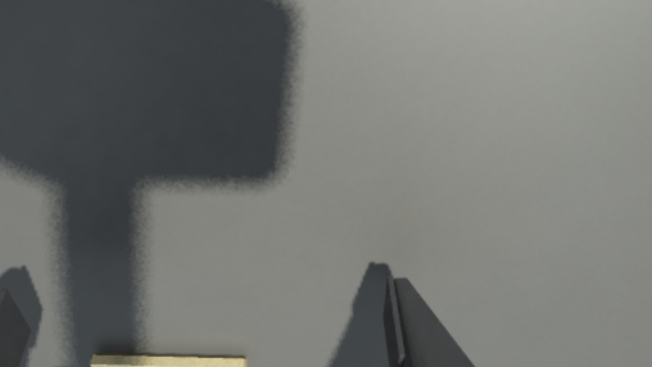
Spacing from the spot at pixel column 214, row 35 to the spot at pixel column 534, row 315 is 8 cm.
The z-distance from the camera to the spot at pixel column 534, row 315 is 12 cm.
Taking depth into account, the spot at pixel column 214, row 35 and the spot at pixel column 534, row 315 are 8 cm apart.
